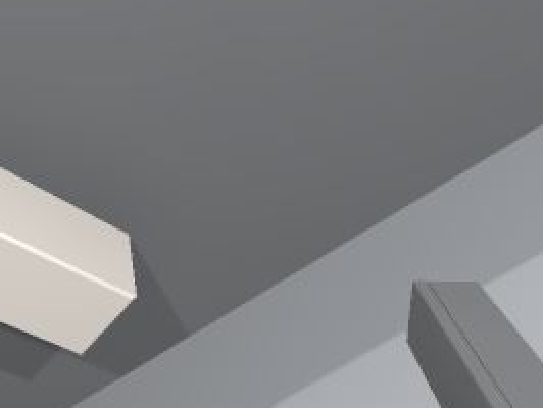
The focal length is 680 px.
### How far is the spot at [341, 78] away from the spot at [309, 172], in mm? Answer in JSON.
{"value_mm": 40}

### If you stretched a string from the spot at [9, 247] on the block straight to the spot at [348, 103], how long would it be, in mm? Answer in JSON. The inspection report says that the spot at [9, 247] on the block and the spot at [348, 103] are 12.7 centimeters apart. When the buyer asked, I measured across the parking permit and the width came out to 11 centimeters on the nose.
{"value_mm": 127}

